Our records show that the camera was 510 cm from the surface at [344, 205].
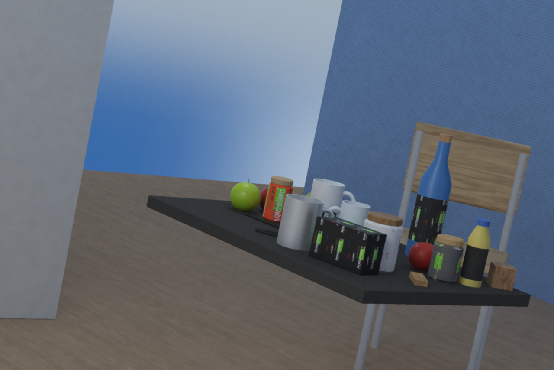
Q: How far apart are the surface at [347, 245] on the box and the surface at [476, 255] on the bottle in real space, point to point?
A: It comes to 42 cm.
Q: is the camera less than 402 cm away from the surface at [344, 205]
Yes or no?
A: No.
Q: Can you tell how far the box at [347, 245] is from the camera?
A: 480 cm from the camera.
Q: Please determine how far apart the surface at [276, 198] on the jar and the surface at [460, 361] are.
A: 313 cm
